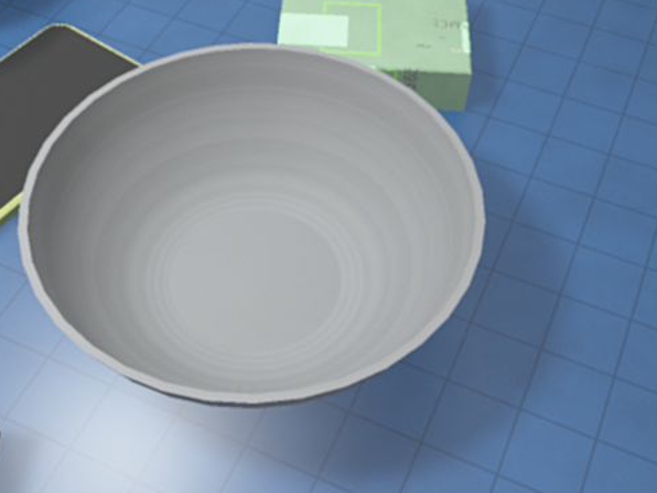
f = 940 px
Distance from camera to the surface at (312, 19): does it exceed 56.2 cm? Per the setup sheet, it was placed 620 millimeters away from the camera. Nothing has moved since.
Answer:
Yes.
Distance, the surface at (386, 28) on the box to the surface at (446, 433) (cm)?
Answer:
Around 27.3 cm.
